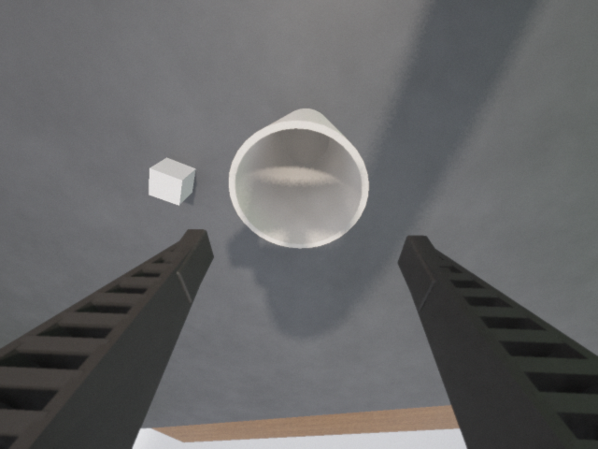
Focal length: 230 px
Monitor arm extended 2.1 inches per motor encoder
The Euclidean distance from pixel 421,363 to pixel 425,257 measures 17.4 inches.
